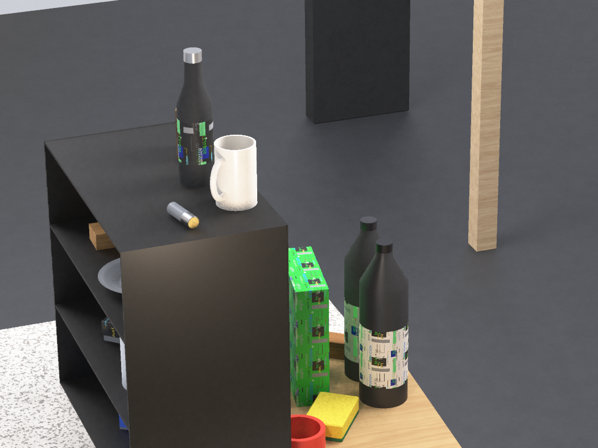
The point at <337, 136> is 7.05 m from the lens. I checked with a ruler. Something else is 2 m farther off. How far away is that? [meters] 9.05
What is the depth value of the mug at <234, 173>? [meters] 3.46
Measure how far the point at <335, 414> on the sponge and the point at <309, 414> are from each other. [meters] 0.05
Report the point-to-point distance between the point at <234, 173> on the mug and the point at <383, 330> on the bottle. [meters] 0.51
